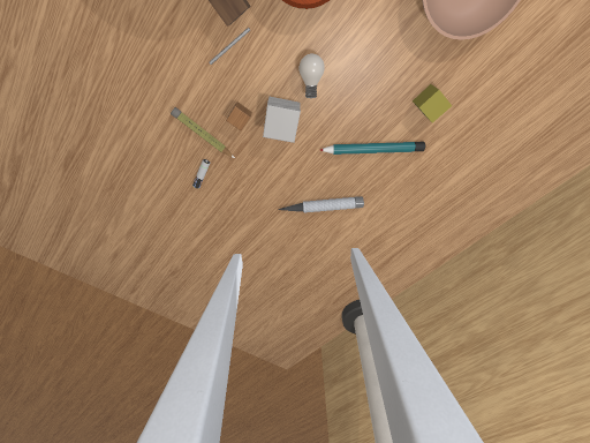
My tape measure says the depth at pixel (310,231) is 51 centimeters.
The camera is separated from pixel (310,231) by 51 centimeters.
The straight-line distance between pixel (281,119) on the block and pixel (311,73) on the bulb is 6 centimeters.
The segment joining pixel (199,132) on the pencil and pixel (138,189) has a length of 14 centimeters.
